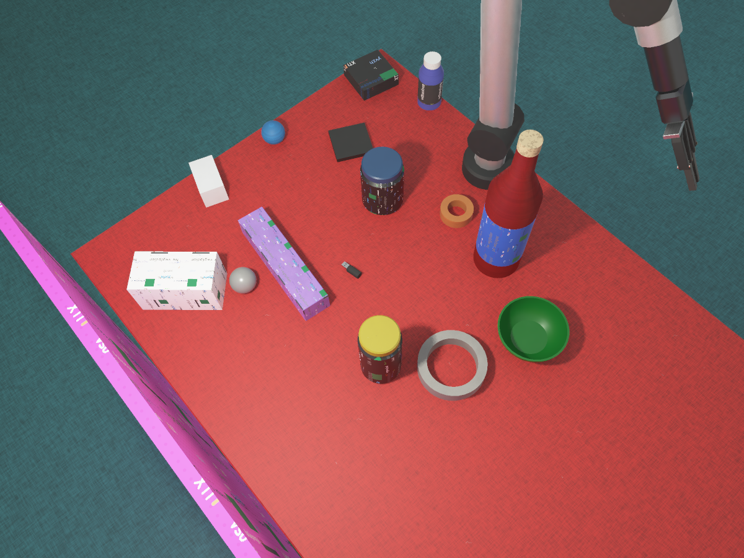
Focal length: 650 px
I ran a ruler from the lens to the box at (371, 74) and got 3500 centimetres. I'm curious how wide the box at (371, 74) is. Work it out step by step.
3500 centimetres can't be right, so I'll go by the picture.
Distance from the camera ≈ 123.7 cm
Edges: (351, 84), (391, 65)
Span in pixels = √((391 - 351)² + (84 - 65)²) = 44 px
Actual span = distance from the camera · span in pixels / focal length = 123.7 · 44 / 650 = 8.4 cm
